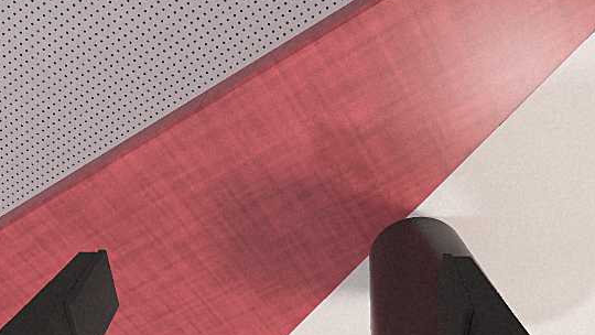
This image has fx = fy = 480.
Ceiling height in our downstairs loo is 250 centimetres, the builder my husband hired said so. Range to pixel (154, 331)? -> 26.5 centimetres.
